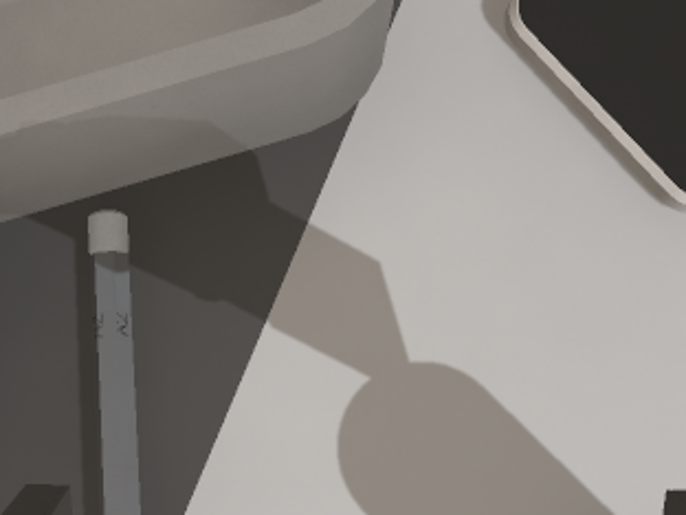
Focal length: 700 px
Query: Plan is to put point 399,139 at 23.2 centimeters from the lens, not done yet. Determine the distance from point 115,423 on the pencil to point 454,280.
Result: 9.2 centimeters
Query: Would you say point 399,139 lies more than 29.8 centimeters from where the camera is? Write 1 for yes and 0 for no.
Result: 0
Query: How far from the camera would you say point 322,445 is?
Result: 17.4 centimeters
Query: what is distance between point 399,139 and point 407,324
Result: 5 centimeters
